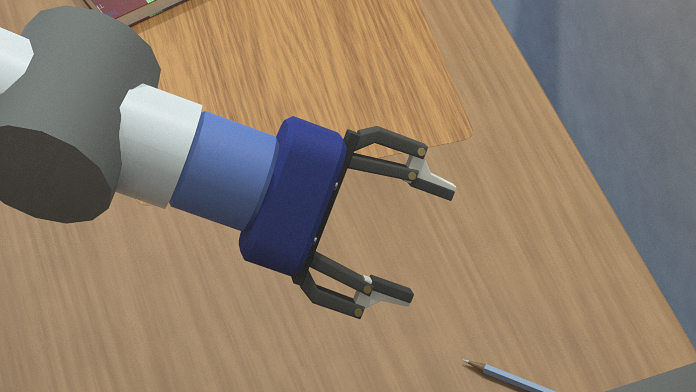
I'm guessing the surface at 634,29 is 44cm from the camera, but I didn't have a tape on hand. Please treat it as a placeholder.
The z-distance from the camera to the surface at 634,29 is 157cm.
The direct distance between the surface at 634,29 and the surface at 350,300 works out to 82cm.
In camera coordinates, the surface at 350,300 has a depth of 85cm.
